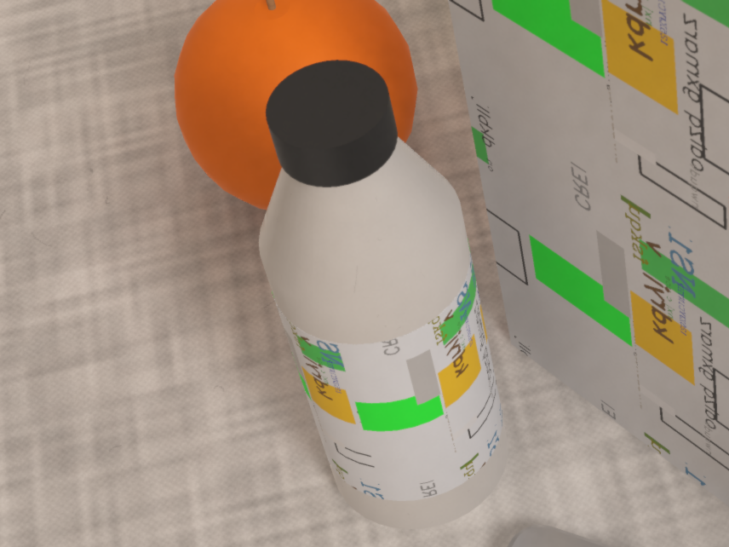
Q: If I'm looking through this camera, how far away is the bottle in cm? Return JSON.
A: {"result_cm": 47}
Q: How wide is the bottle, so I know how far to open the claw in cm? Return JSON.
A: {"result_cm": 5.2}
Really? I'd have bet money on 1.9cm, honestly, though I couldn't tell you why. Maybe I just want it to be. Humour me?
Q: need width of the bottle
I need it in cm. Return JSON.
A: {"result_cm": 5.2}
